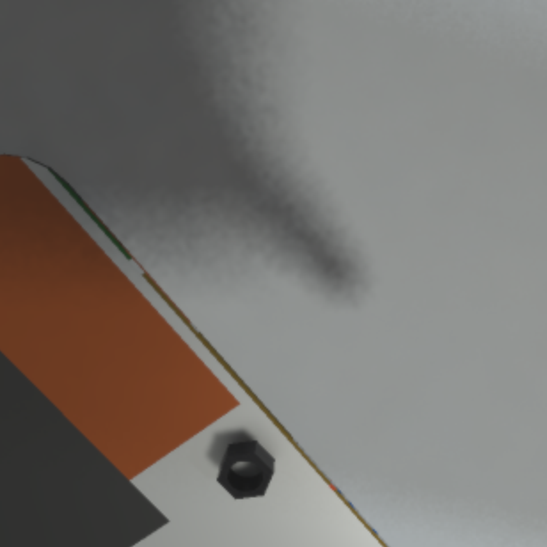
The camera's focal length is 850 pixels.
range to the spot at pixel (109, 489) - 6.6 inches.
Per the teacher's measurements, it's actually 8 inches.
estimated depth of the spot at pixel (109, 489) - 8 inches.
